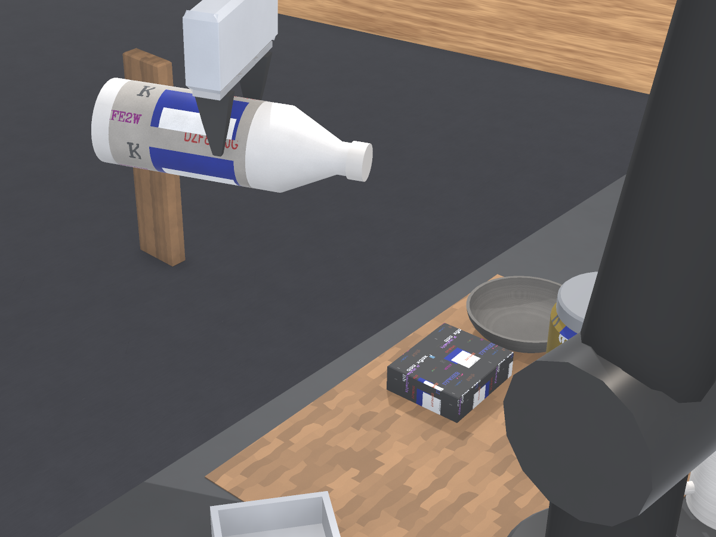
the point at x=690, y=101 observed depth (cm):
59.6
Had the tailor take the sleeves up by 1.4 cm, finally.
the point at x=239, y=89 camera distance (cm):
358.8
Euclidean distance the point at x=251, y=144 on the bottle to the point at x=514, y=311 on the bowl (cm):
35.7
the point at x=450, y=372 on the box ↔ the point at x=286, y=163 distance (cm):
24.4
